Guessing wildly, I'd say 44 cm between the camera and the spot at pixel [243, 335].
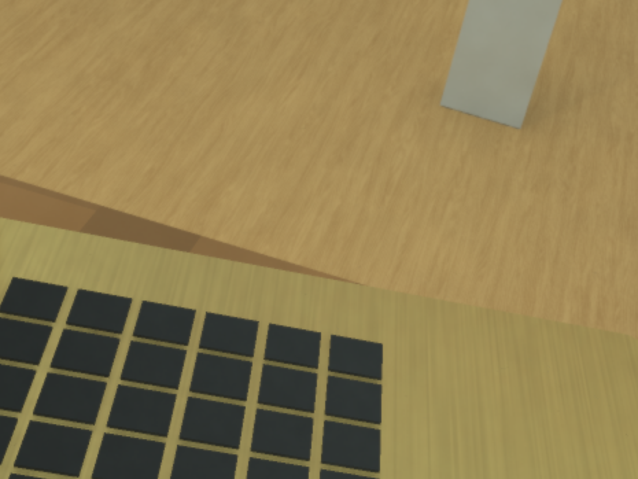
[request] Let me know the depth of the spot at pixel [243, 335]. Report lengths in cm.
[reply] 35.9 cm
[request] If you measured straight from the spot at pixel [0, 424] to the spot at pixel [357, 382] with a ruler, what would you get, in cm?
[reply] 10 cm
